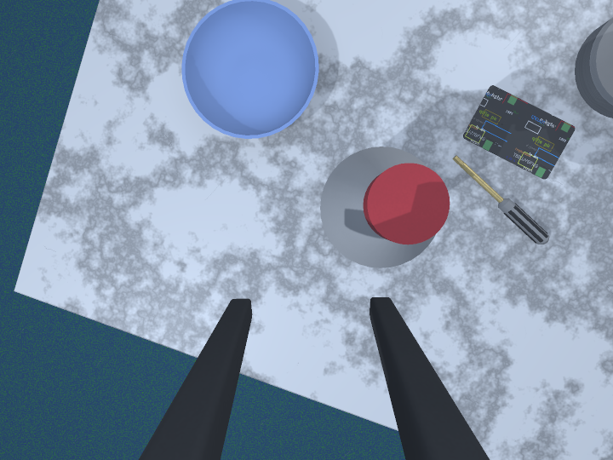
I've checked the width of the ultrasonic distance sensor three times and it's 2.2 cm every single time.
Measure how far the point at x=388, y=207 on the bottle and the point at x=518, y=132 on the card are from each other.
Estimated: 25.8 cm.

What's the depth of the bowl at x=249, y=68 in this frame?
I'd say 31.3 cm.

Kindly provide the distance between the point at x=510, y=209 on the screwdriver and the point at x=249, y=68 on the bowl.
Close to 27 cm.

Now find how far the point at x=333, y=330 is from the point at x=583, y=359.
23.4 cm

